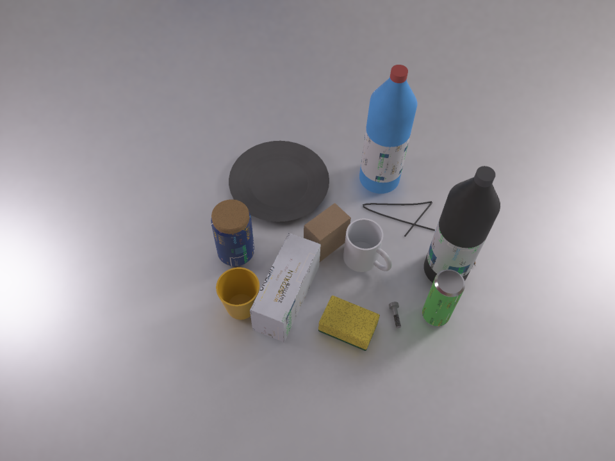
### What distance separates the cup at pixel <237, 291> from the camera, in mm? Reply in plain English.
The distance from the camera to the cup at pixel <237, 291> is 1209mm.

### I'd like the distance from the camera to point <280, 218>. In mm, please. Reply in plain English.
The depth of point <280, 218> is 1297mm.

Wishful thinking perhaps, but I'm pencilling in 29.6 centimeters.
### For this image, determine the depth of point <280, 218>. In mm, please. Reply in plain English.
The distance from the camera to point <280, 218> is 1297mm.

